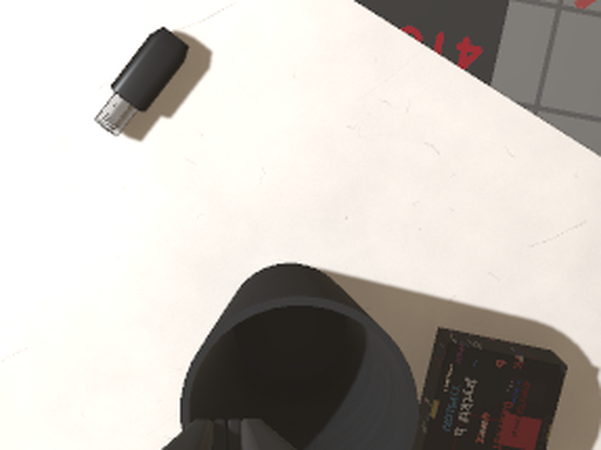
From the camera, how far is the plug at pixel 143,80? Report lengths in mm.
333 mm
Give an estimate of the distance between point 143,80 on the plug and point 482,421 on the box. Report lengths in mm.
200 mm
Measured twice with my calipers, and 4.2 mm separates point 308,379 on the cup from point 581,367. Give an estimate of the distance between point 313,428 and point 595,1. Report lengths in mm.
211 mm
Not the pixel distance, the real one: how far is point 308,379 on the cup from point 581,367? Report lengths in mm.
4.2 mm can't be right. It looks like about 120 mm.
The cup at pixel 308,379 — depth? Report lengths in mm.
369 mm
